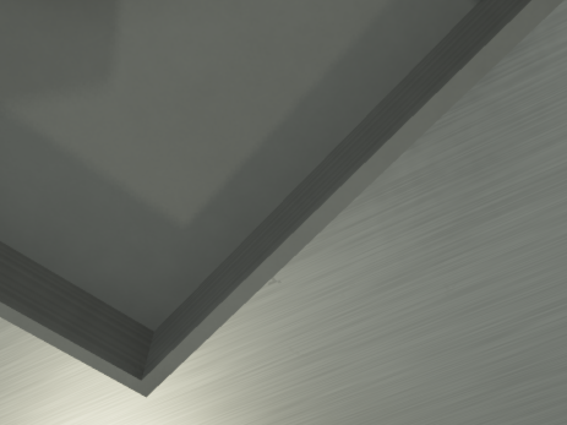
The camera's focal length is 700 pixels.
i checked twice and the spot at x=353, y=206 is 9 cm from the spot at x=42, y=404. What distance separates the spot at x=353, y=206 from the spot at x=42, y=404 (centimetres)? 9 cm
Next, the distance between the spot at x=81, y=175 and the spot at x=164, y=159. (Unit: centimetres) 1.6 cm
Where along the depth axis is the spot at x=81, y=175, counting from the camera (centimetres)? 12.6 cm
